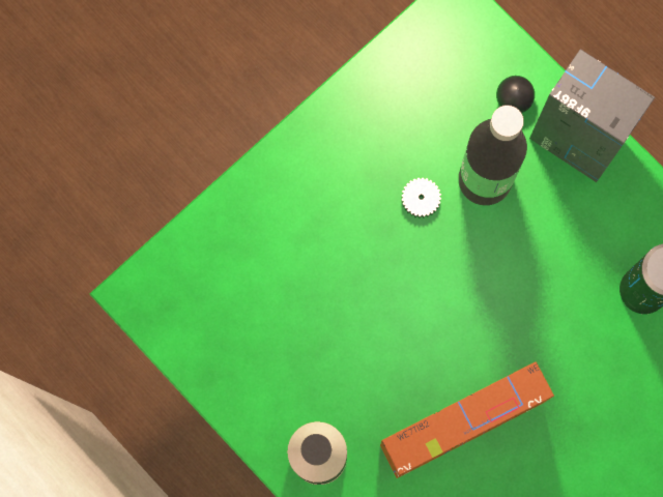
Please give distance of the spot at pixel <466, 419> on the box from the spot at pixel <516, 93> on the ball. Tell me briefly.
Roughly 0.37 m.
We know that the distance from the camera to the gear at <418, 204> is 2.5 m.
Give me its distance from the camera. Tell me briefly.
From what you told me, 2.5 m.
